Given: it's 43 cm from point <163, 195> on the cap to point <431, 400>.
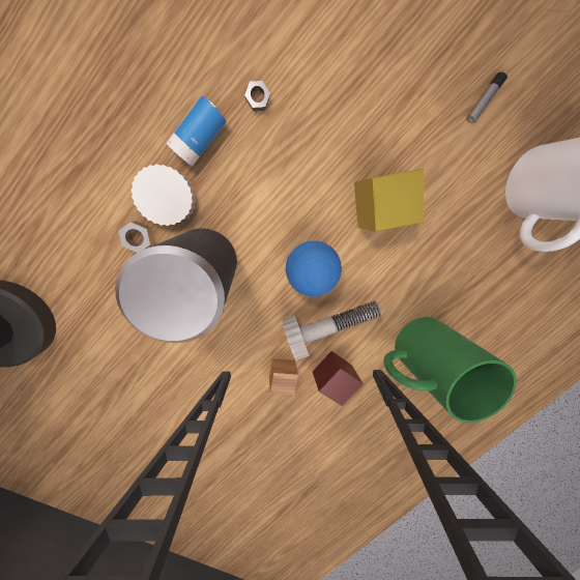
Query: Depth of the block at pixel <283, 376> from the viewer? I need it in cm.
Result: 29.9 cm
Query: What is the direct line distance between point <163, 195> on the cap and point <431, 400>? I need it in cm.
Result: 43 cm
